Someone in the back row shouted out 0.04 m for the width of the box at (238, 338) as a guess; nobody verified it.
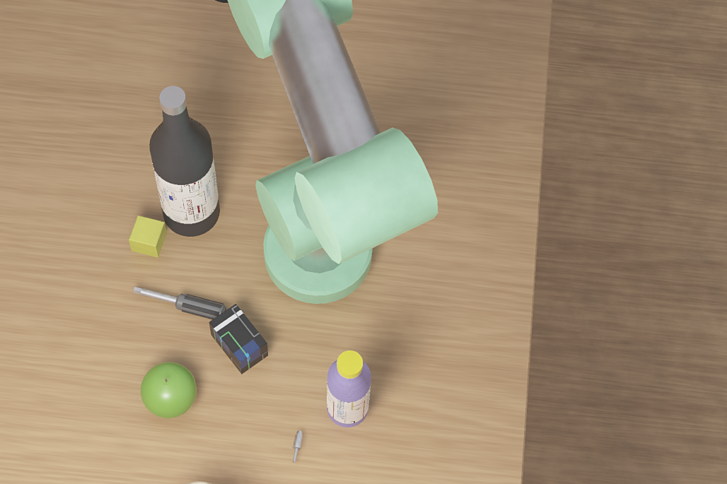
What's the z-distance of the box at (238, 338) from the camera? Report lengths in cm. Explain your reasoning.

True span ≈ 4.7 cm
Edges: (223, 350), (254, 326)
Span in pixels = √((254 − 223)² + (350 − 326)²) = 39 px
Focal length ≈ 1530 px
Depth = focal length × true span / span in pixels = 1530 × 4.7 / 39 = 184.4 cm
